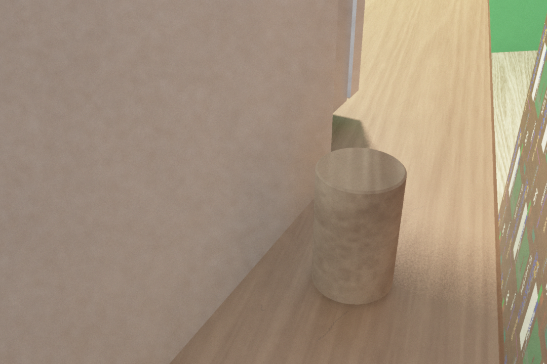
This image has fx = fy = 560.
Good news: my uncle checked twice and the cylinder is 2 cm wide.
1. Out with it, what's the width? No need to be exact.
2 cm
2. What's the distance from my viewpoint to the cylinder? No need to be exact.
12 cm.
